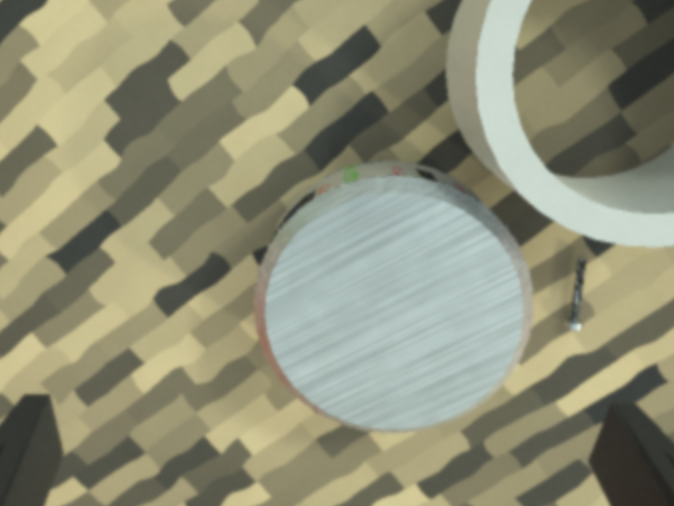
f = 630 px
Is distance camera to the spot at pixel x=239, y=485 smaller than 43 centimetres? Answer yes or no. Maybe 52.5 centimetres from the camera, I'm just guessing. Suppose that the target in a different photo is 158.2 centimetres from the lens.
Yes.
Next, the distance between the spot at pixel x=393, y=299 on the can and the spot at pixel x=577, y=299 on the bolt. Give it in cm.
Roughly 7.3 centimetres.
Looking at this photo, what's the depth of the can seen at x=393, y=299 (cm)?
Roughly 19.3 centimetres.
